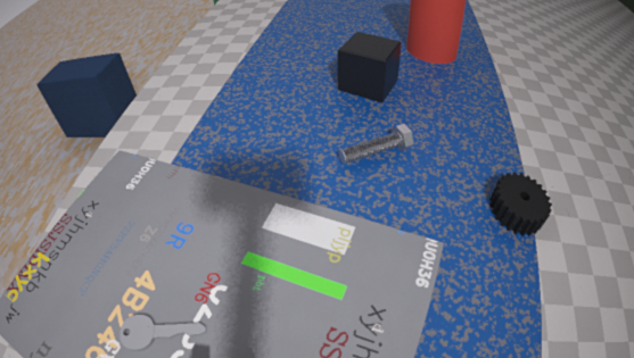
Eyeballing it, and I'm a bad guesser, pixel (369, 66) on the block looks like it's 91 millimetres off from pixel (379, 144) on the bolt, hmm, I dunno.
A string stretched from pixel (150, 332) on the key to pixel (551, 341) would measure 208 millimetres.
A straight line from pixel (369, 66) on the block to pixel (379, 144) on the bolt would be 70 millimetres long.
